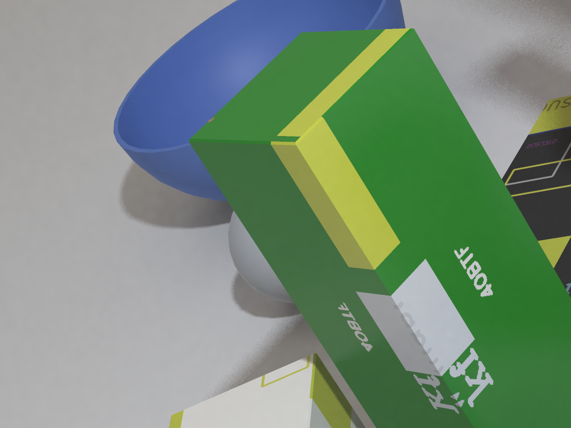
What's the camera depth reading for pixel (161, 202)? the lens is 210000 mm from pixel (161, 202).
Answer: About 1262 mm, going by the photo. Is 210000 mm a typo?
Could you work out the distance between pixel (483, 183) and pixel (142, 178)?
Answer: 550 mm
